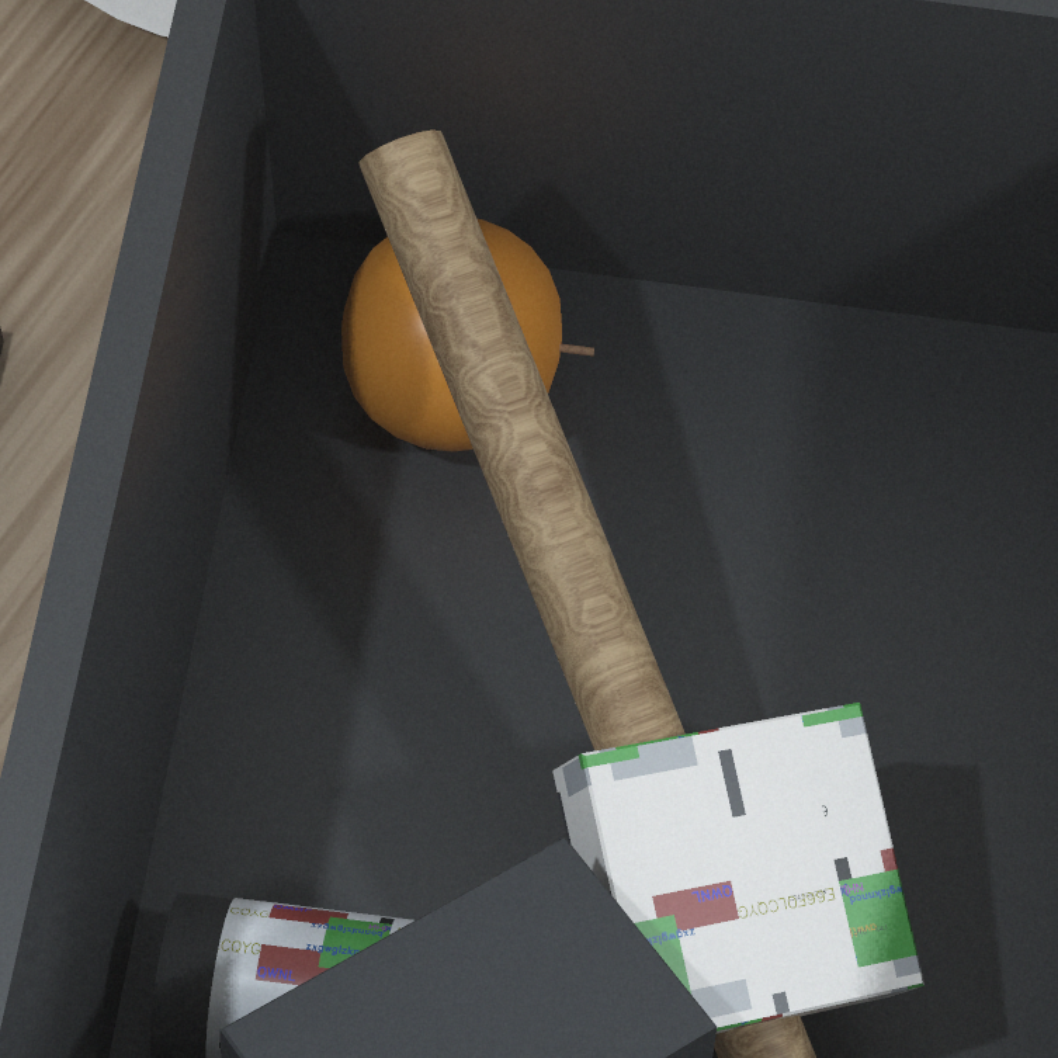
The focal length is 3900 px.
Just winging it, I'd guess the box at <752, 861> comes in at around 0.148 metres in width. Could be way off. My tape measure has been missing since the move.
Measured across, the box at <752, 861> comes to 0.079 metres.
